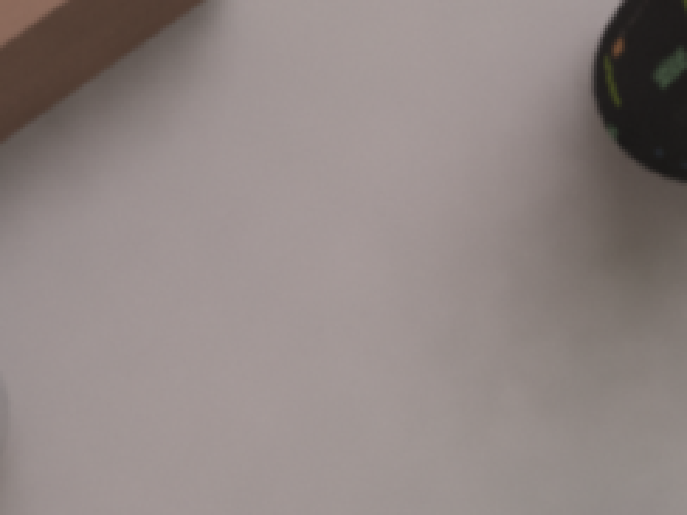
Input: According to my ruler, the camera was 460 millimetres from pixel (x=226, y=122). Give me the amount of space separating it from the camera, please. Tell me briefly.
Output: According to the information above, 460 millimetres.
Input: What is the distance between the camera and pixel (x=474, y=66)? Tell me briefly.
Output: Depth: 460 millimetres.
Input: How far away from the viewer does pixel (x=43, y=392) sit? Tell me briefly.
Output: That's 453 millimetres.
